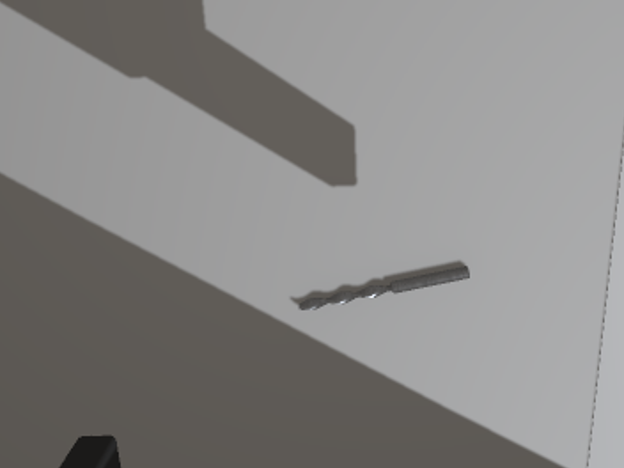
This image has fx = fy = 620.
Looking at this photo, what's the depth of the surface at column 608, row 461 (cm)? 20 centimetres
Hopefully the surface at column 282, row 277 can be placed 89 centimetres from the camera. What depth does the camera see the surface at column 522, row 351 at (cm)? 18.9 centimetres
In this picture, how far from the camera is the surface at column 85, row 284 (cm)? 19.6 centimetres
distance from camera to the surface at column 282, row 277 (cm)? 18.8 centimetres
